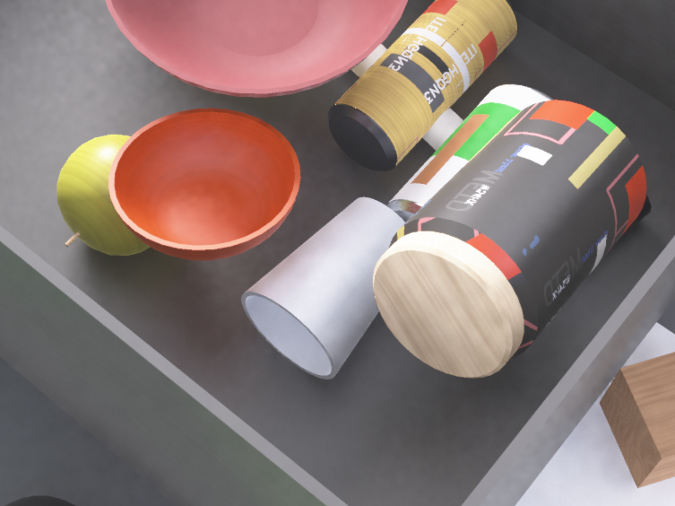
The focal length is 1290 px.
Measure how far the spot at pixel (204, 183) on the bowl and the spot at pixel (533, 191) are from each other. Around 8 inches.
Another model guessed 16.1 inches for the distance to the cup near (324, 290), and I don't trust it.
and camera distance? It's 27.4 inches away.
